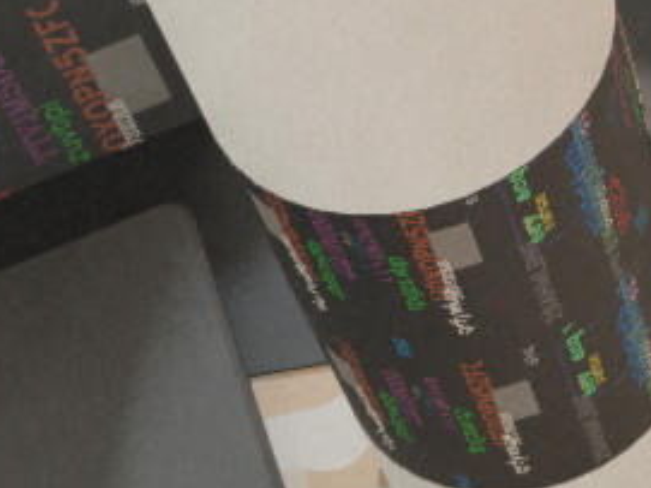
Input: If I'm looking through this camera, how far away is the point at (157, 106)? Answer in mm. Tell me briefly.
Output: Close to 698 millimeters.
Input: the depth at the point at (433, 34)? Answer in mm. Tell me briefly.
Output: 431 millimeters, roughly.
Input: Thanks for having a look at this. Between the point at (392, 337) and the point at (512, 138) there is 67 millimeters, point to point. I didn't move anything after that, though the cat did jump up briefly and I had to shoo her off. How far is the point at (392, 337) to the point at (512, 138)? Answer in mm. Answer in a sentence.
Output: You said it's 67 millimeters.
